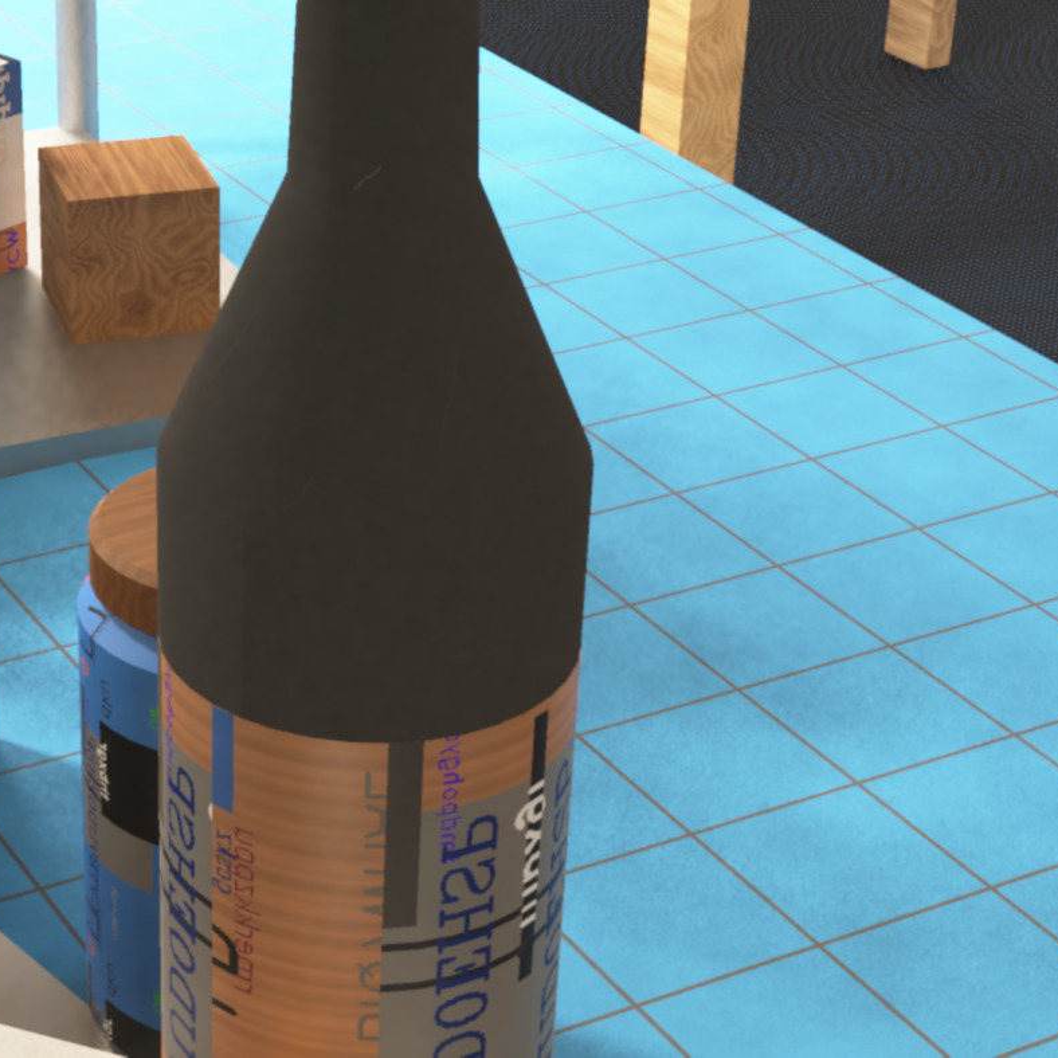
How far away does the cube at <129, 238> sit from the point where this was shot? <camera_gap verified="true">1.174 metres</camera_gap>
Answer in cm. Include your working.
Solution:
Distance = 117.4 cm (from the question)
Answer: 117.4 cm
